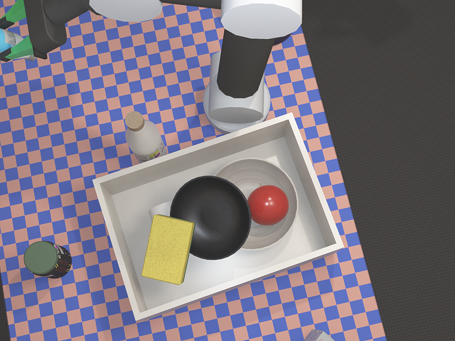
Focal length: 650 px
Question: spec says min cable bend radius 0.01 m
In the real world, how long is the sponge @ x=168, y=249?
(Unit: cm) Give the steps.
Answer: Distance ≈ 111.8 cm
Endpoints: (161, 281), (174, 217)
Apparent span = √((174 - 161)² + (281 - 217)²) = 65 px
Real span = distance · apparent span / focal length = 111.8 · 65 / 650 = 11.2 cm
